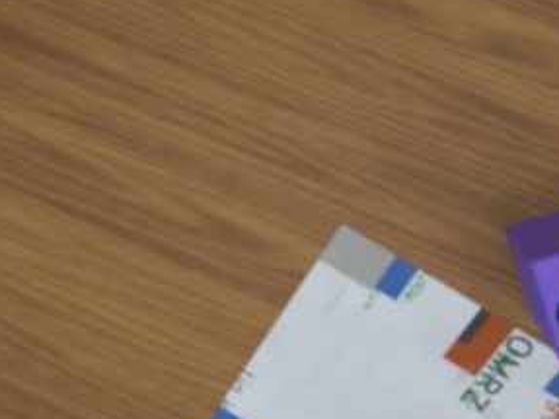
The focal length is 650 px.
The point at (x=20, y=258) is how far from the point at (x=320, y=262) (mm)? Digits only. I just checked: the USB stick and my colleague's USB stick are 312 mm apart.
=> 115
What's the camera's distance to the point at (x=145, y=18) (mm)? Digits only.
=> 216
